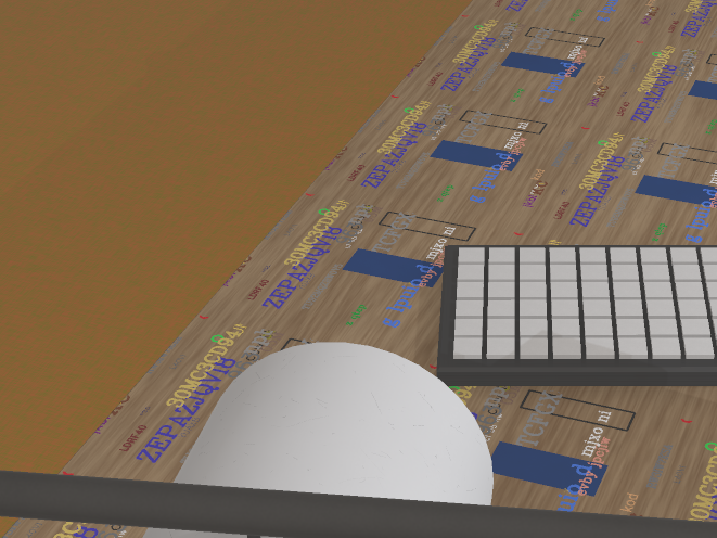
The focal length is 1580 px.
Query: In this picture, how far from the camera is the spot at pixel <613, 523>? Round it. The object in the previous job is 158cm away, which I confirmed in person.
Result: 35cm
